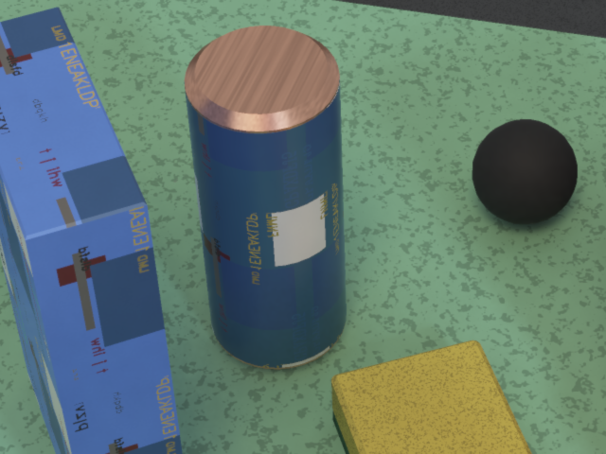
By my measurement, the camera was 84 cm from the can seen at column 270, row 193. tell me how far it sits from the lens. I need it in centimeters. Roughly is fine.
It's 84 cm away.
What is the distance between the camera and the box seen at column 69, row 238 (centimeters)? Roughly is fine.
That's 70 cm.
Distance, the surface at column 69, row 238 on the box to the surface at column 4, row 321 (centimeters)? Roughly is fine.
I get 29 cm.
